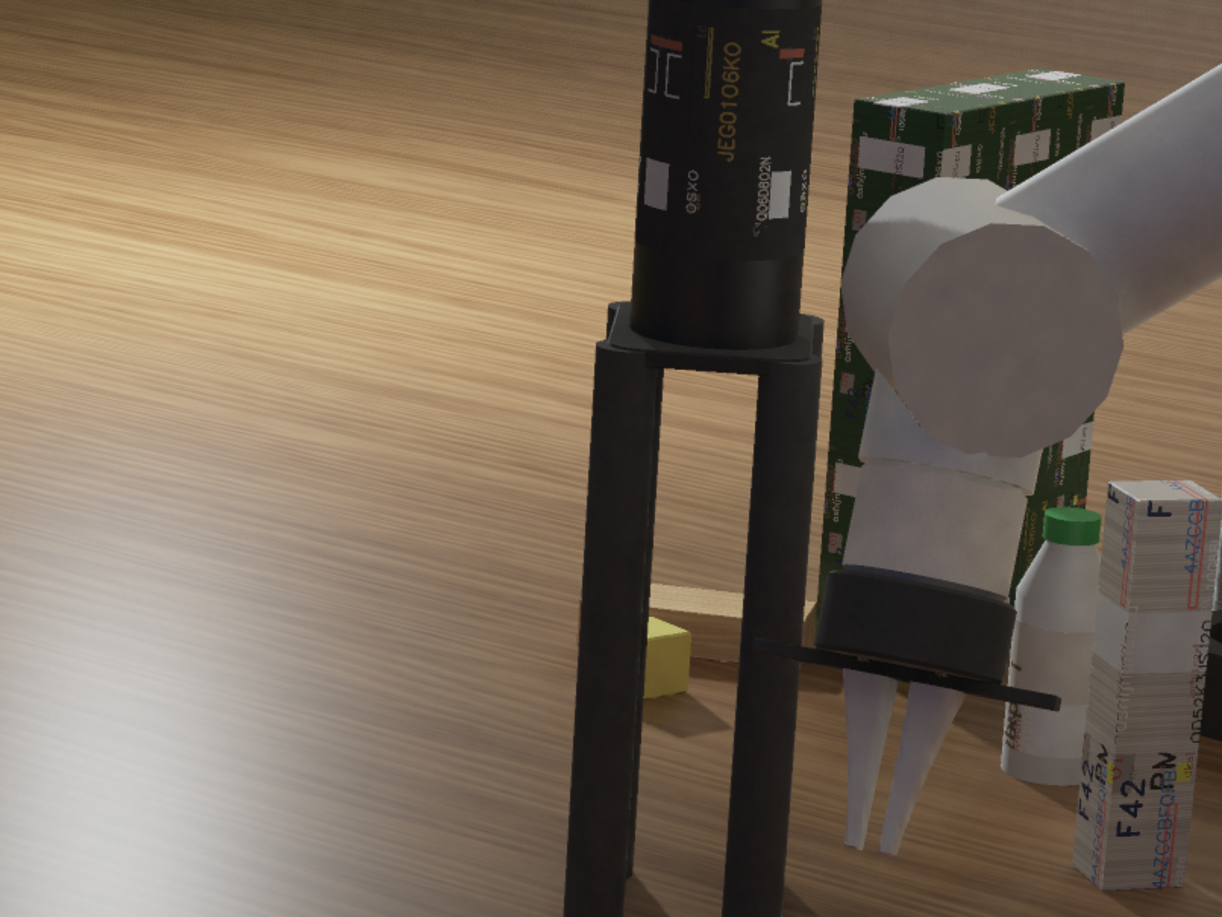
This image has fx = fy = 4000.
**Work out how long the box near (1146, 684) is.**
Approximately 0.2 m.

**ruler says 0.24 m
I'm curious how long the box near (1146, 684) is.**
According to the information above, 0.24 m.

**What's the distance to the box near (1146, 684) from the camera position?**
That's 2.29 m.

